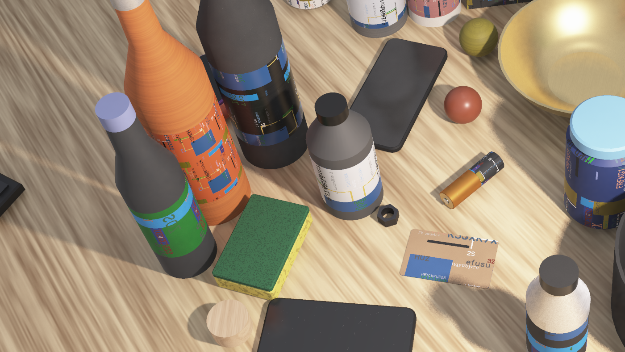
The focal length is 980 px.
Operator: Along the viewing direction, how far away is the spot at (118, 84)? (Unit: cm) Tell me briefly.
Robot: 116.6 cm, roughly.
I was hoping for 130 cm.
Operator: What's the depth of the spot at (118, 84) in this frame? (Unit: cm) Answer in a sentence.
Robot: Its depth is about 116.6 cm.
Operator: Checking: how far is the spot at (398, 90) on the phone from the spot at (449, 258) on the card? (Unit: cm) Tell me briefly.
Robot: Estimated: 22 cm.
